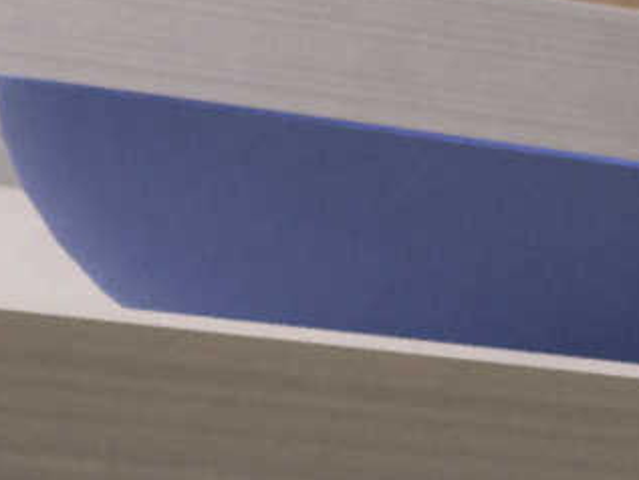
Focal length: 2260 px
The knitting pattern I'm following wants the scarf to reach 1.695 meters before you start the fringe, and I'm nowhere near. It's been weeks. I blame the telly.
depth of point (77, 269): 0.546 meters
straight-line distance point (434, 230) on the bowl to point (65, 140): 0.054 meters
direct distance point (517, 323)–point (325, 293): 0.024 meters
